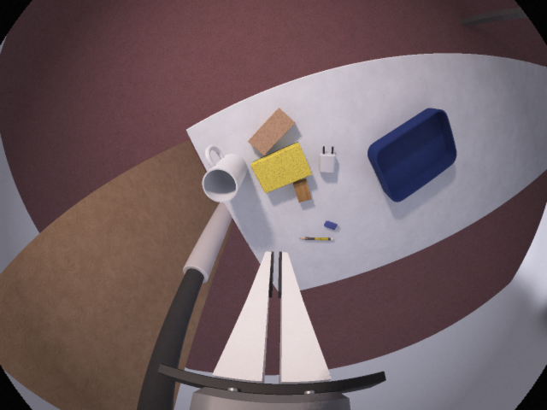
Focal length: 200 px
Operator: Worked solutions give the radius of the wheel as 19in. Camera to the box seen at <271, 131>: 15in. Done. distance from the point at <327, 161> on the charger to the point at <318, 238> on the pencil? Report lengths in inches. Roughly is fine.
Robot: 9
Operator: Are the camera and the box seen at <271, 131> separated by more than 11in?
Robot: yes
